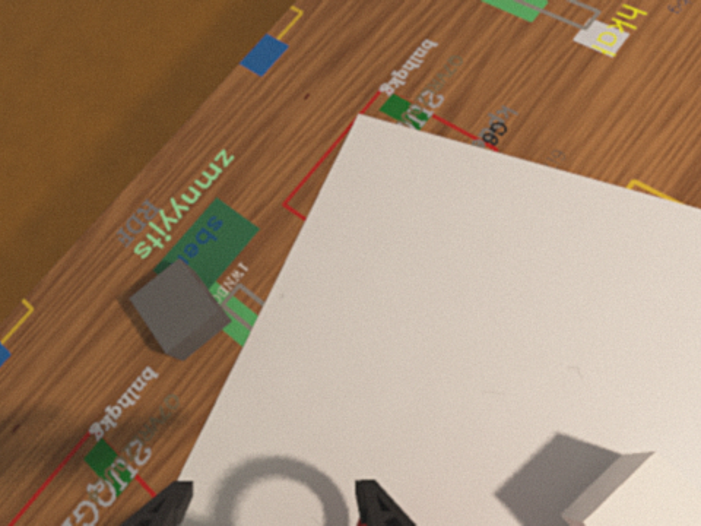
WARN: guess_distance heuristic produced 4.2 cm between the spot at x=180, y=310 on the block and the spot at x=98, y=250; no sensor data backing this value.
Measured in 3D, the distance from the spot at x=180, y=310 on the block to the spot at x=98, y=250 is 9.2 cm.
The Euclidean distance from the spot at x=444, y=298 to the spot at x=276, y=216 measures 11.4 cm.
